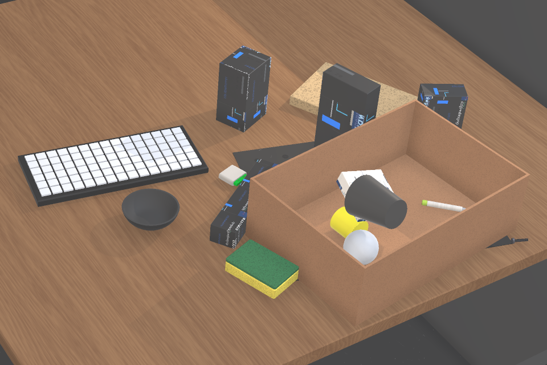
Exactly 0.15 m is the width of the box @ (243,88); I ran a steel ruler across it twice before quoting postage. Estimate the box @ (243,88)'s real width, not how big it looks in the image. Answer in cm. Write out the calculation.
Real size ≈ 15.0 cm (your figure)
So the width is 15.0 cm.
